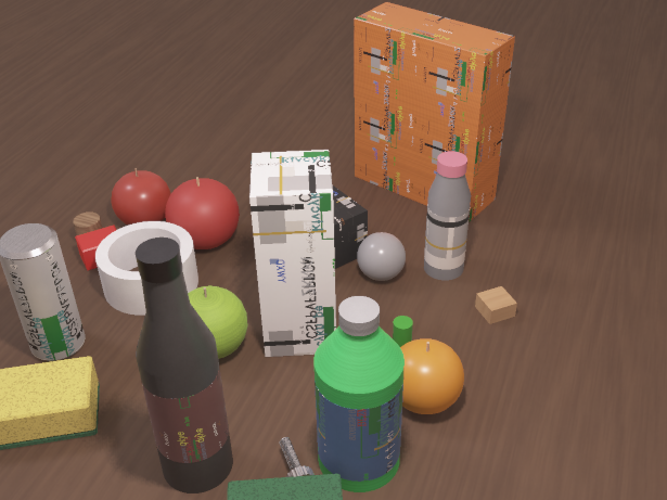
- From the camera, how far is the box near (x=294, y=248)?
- It's 72.1cm away.
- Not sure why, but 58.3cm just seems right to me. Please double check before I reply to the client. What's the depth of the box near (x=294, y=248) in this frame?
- About 72.1cm from the camera.
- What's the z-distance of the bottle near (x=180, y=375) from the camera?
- The bottle near (x=180, y=375) sits about 59.3cm away.
